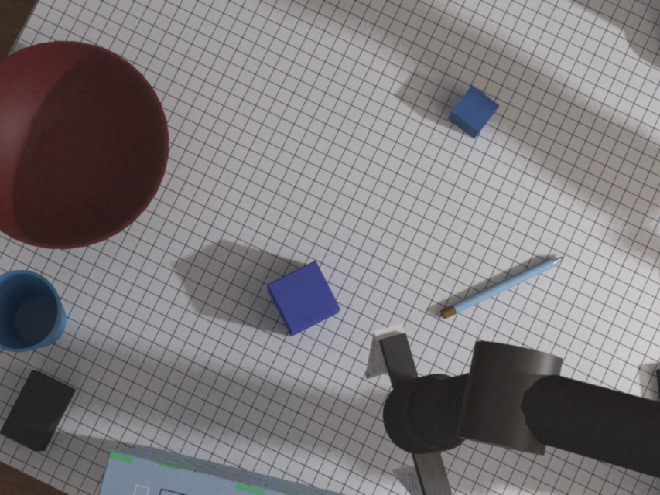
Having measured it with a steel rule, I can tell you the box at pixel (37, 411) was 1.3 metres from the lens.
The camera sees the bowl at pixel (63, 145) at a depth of 1.37 metres.
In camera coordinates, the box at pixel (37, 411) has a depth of 1.3 metres.
